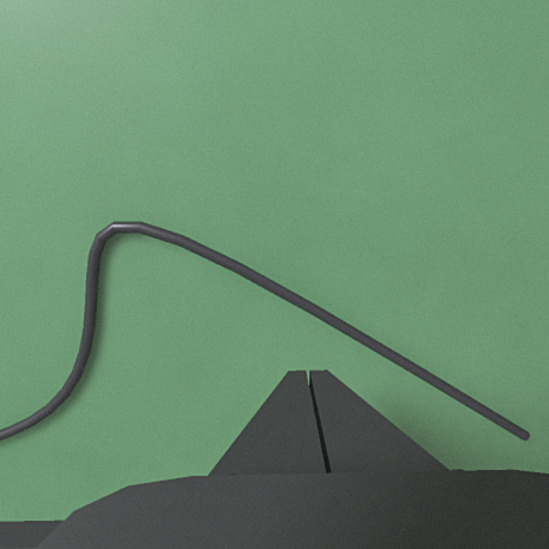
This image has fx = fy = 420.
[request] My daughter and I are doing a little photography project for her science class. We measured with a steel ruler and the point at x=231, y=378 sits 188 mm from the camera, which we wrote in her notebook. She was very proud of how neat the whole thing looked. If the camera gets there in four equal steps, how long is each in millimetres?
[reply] 47 mm
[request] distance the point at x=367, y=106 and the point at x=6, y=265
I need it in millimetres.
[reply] about 156 mm
